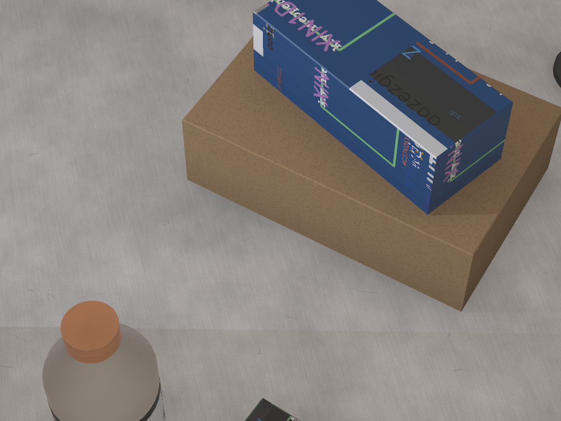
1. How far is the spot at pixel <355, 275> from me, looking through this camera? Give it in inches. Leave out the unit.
33.8
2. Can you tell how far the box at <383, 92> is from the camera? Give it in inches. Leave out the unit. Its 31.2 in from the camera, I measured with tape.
31.2
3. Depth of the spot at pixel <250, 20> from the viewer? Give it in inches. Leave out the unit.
39.5
